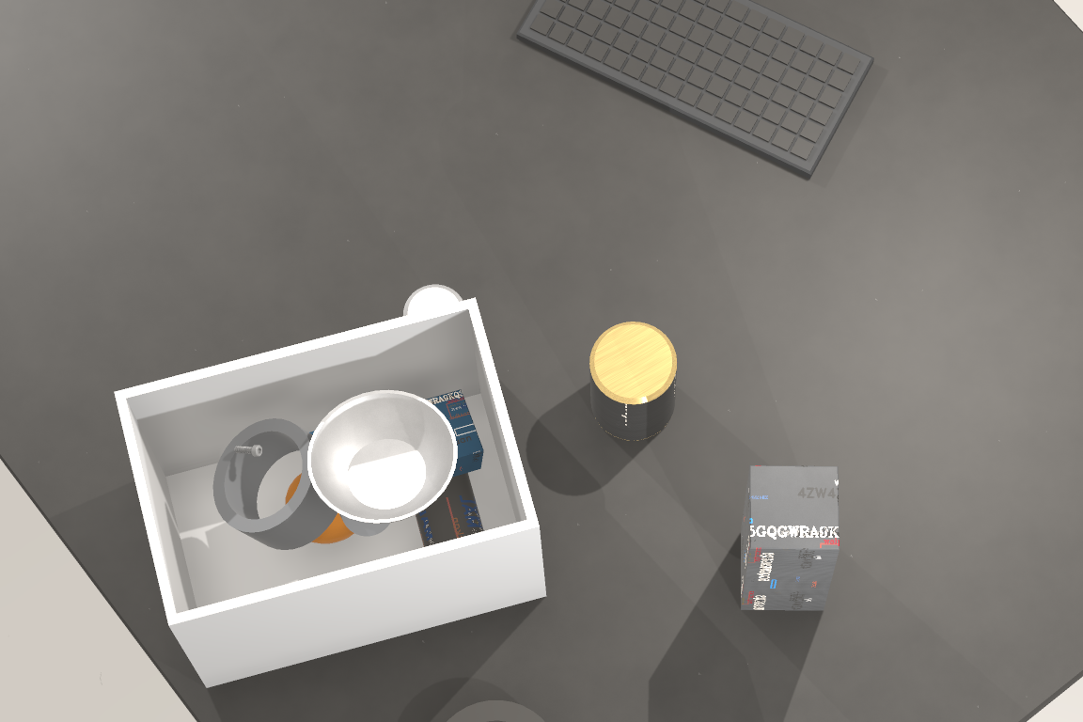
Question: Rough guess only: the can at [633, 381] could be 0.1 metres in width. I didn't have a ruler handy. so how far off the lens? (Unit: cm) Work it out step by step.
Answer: Physical size ~ 7.1 cm
Opposite edges: (590, 381), (675, 381)
Size in the image = 675 - 590 = 85 px
Focal length ~ 2930 px
Distance = focal length * physical size / size in the image = 2930 * 7.1 / 85 = 244.7 cm
